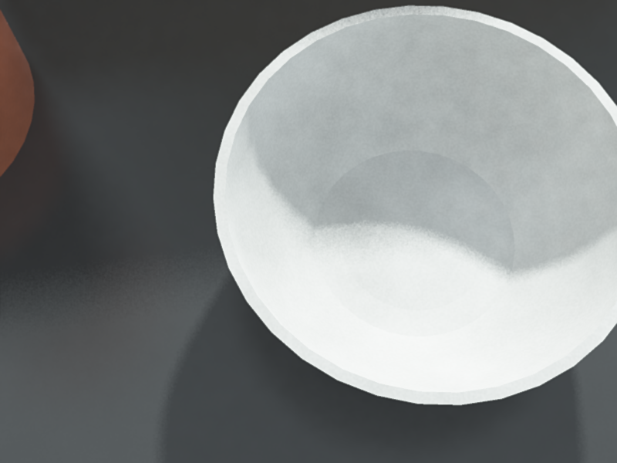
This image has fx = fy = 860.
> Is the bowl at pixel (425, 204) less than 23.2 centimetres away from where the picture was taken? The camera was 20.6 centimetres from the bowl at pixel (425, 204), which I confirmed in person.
Yes
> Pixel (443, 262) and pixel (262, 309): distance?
5.5 centimetres
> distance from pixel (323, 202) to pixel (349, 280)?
2 centimetres
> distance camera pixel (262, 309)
16.5 centimetres
